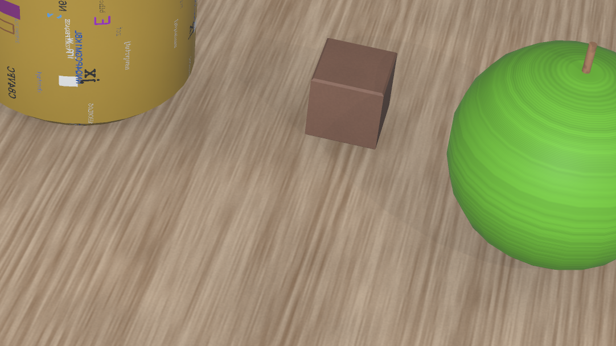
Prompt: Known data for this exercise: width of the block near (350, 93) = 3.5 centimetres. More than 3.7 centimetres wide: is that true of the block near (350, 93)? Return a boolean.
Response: False

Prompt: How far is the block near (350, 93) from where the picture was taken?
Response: 64.3 centimetres

